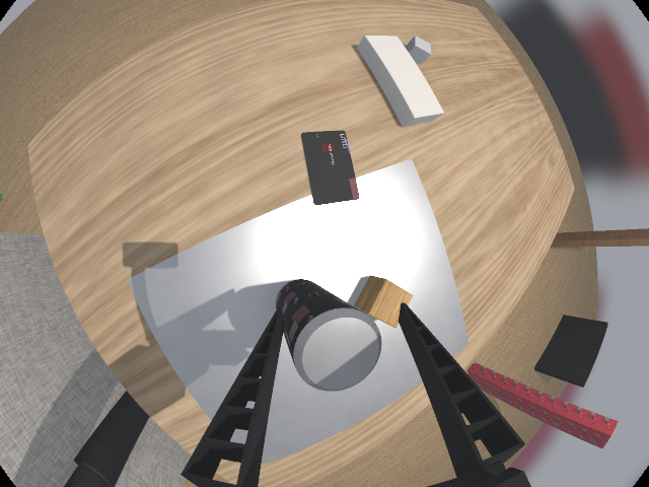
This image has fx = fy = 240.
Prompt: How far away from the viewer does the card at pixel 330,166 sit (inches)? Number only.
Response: 10.4

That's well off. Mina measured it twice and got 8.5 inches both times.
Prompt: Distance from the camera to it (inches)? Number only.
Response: 8.5

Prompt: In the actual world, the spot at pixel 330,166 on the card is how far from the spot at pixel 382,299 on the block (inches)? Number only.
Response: 5

